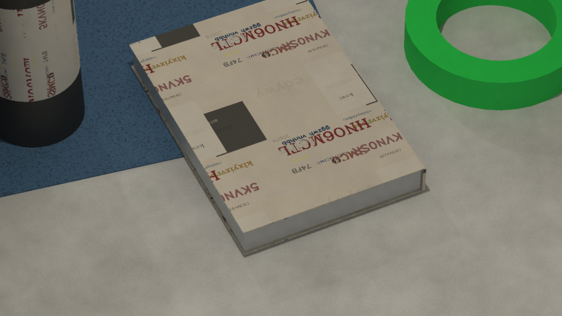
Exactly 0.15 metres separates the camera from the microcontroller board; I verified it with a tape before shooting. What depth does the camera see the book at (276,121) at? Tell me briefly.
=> Close to 1.35 metres.
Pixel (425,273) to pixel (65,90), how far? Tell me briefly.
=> Close to 0.24 metres.
